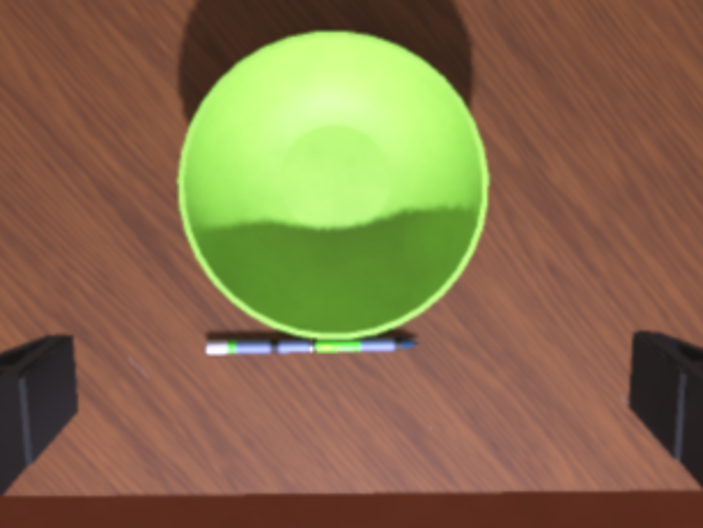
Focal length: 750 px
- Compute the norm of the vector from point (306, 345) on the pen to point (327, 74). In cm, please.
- 17.7 cm
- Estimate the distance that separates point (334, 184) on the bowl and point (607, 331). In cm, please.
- 21.1 cm
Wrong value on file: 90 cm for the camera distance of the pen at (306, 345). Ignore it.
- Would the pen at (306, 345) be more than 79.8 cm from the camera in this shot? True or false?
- false
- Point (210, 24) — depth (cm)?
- 46.5 cm
